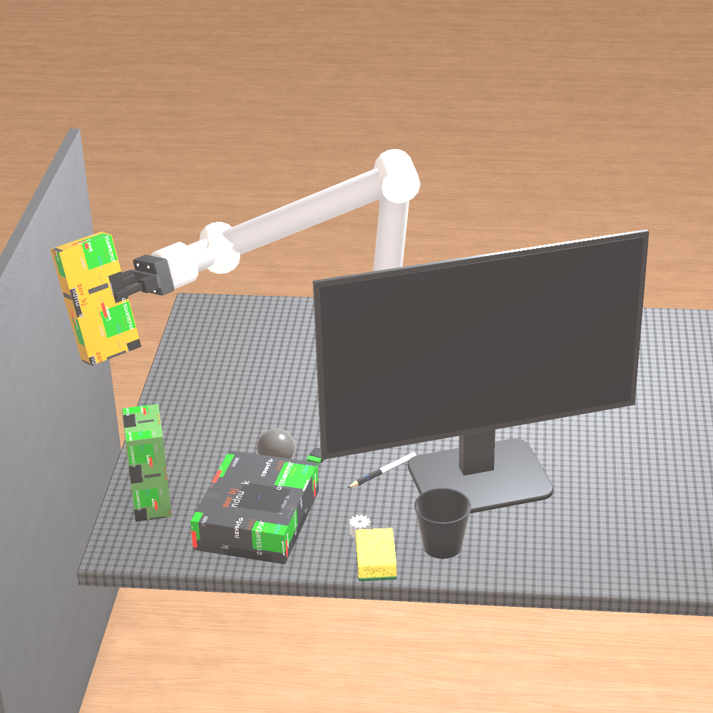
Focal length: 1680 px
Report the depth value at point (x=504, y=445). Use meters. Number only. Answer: 2.92
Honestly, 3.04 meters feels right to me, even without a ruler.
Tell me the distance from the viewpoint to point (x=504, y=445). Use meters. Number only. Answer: 2.92
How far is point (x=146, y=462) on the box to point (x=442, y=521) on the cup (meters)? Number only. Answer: 0.49
